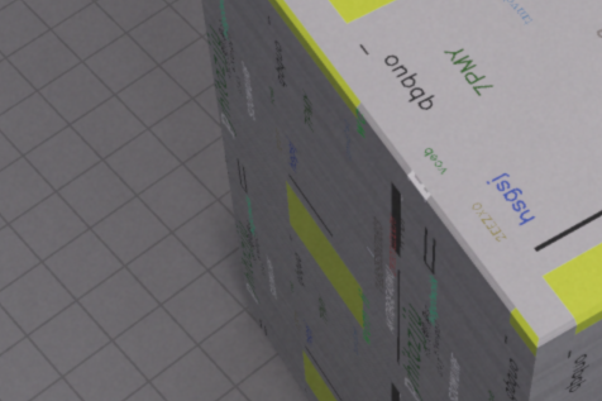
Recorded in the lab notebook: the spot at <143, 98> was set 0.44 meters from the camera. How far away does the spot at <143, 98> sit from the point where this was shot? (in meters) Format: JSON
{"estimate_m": 0.44}

